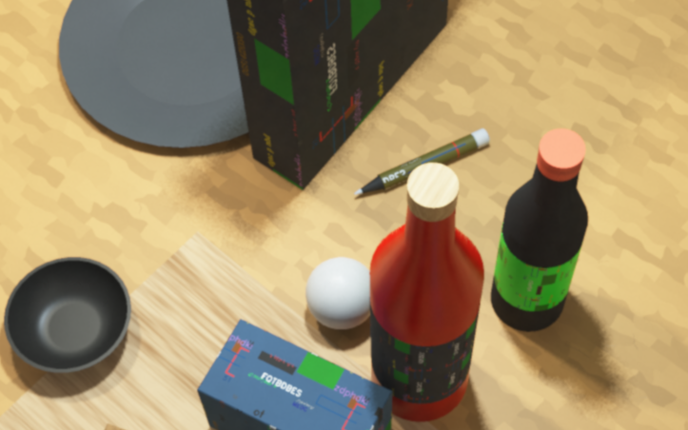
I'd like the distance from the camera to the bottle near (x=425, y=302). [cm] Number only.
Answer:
84.7
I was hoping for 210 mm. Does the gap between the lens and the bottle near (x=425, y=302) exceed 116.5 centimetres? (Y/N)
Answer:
N
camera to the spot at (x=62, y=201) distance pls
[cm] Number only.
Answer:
112.5
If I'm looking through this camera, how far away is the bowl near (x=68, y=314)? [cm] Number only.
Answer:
106.9
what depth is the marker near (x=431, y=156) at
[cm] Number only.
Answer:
112.1
